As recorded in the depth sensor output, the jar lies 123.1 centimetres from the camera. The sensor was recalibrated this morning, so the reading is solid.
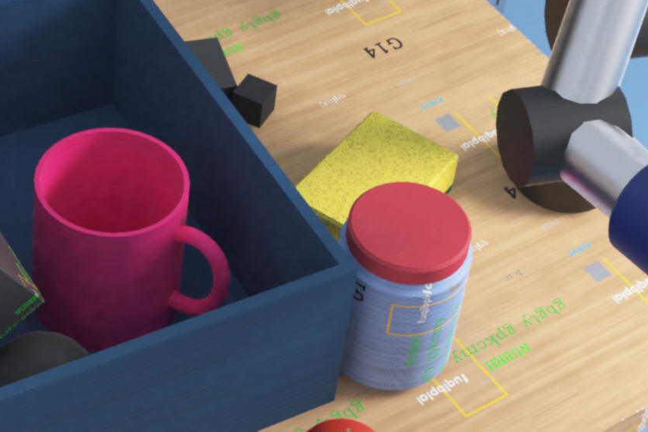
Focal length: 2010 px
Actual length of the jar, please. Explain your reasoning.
Distance = 123.1 cm (given)
Edge pixels: (405, 182), (405, 389)
Apparent span = 389 - 182 = 207 px
Physical span = distance · apparent span / focal length = 123.1 · 207 / 2010 = 12.7 cm
